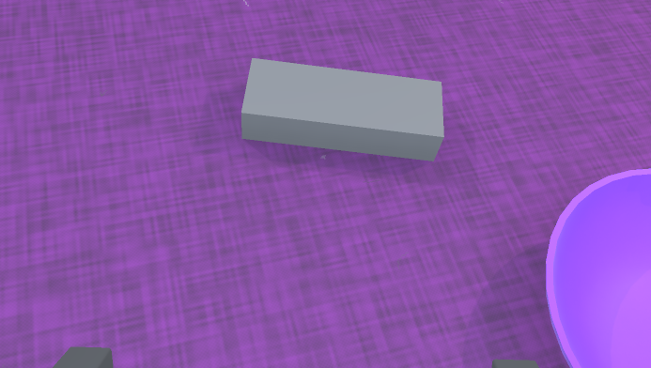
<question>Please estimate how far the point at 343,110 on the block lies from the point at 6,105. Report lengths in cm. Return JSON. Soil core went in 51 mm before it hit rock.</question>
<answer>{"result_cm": 17}</answer>
